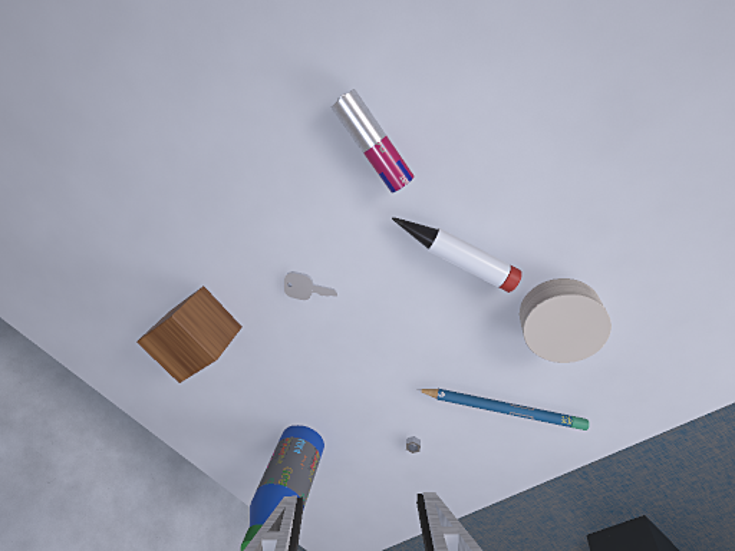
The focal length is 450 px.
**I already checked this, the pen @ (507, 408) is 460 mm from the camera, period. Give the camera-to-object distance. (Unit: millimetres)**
460

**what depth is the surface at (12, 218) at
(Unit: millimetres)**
477

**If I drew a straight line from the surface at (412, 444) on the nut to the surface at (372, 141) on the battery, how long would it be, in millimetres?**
343

